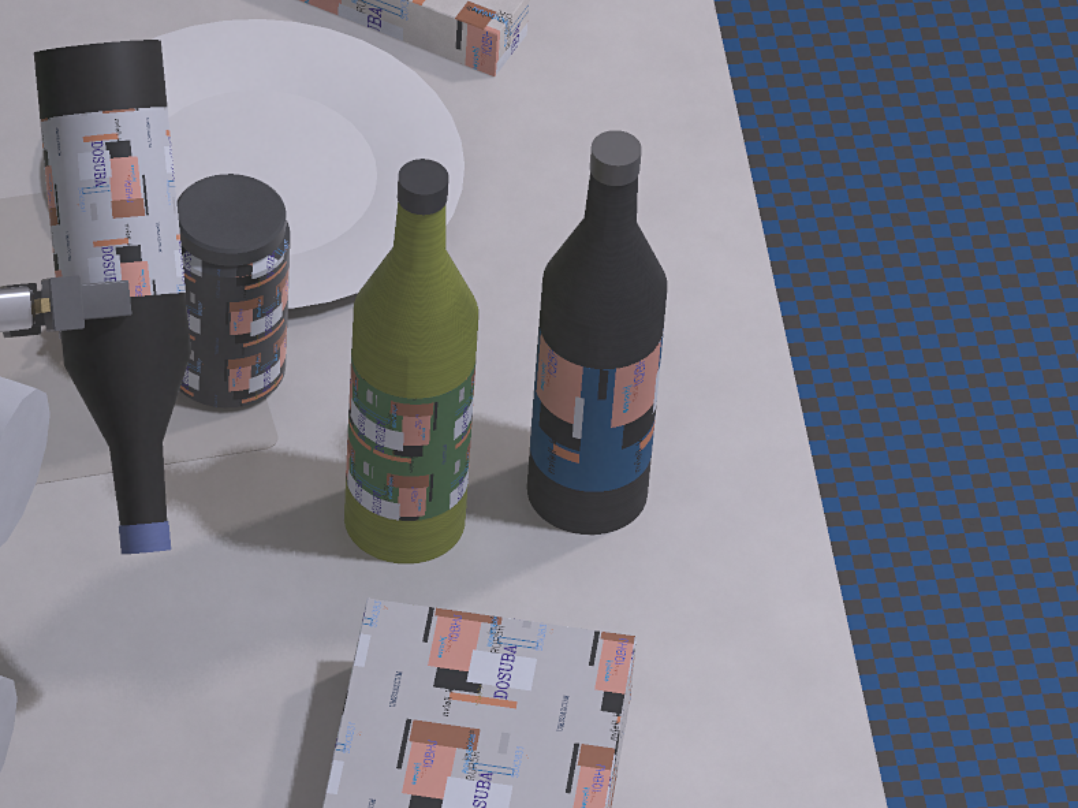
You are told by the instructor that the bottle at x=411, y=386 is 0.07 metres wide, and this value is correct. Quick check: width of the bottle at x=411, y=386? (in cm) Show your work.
Real span = 7.0 cm (from the question)
Answer: 7.0 cm
